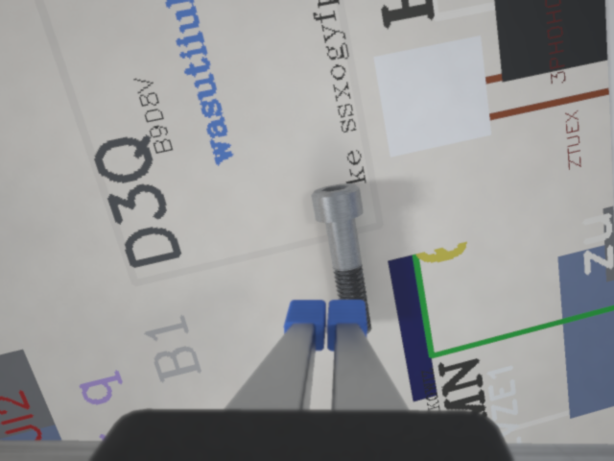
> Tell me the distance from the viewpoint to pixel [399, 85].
23.7cm
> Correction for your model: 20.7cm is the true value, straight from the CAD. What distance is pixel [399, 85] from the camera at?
20.7cm
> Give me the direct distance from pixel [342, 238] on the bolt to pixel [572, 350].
15.1cm
